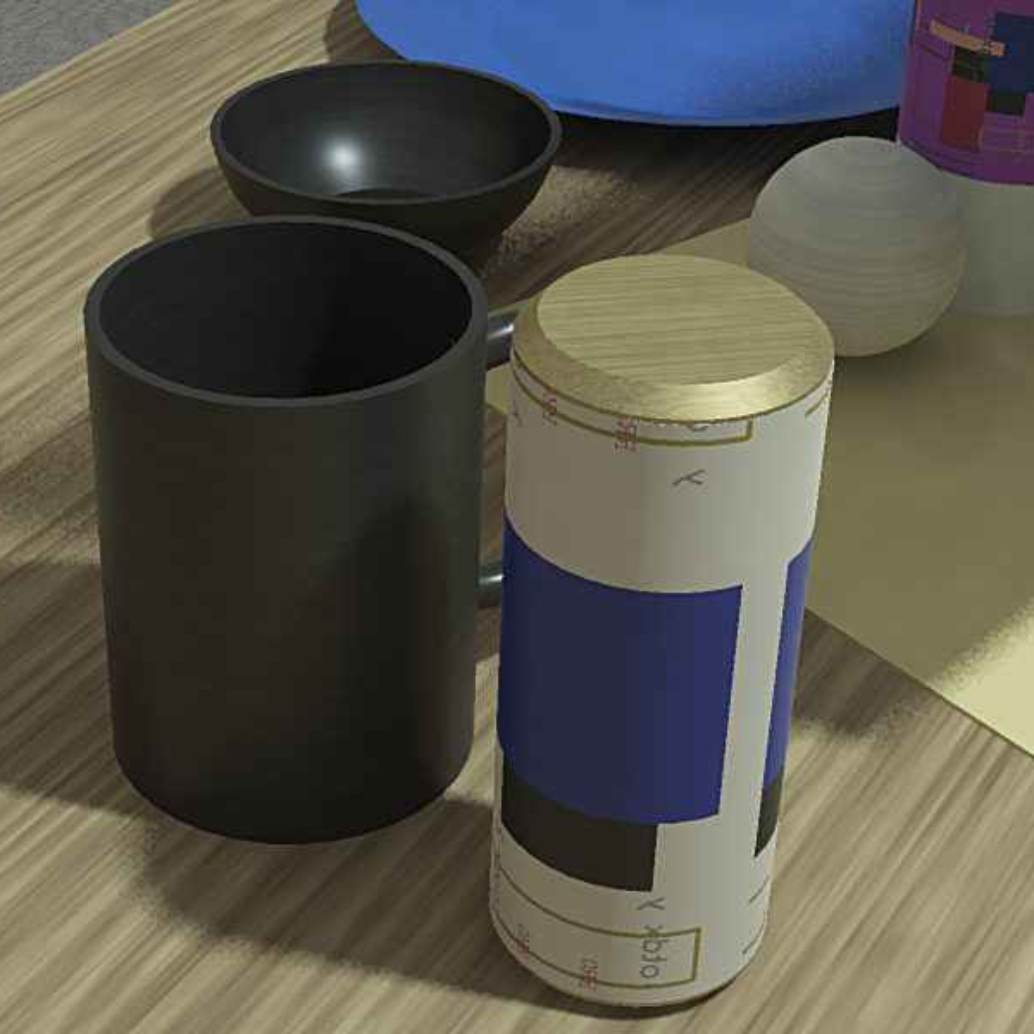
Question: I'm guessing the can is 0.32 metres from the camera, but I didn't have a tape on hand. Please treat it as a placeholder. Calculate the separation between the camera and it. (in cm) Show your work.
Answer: True size ≈ 5.2 cm
Endpoints: (500, 624), (799, 636)
Size in the image = √((799 - 500)² + (636 - 624)²) = 299 px
Focal length ≈ 2440 px
Depth = focal length · true size / size in the image = 2440 · 5.2 / 299 = 42.4 cm
